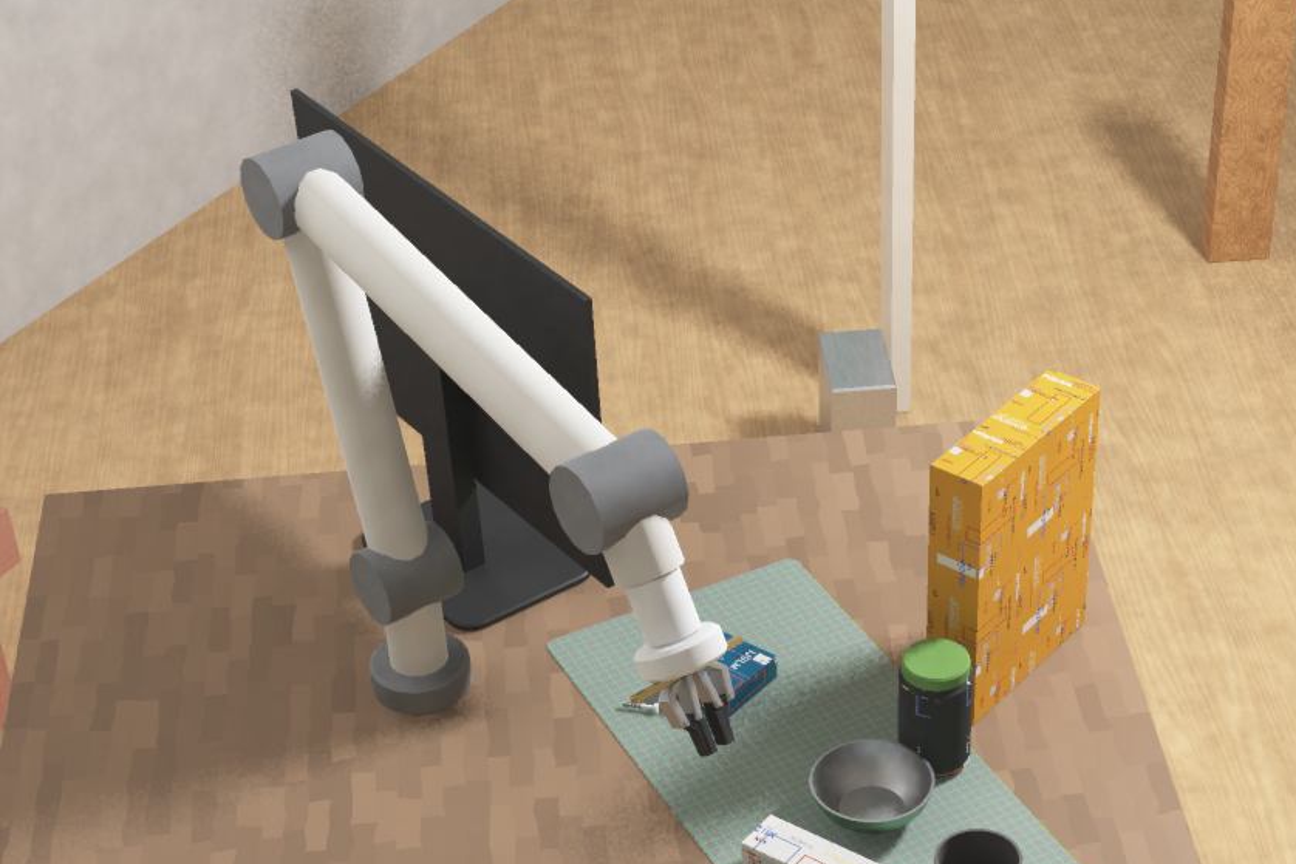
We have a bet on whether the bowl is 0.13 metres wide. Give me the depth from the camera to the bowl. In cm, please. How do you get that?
Real size ≈ 11.4 cm
Edge pixels: (811, 786), (933, 786)
Size in pixels = 933 - 811 = 122 px
Focal length ≈ 2640 px
Depth = focal length × real size / size in pixels = 2640 × 11.4 / 122 = 246.7 cm
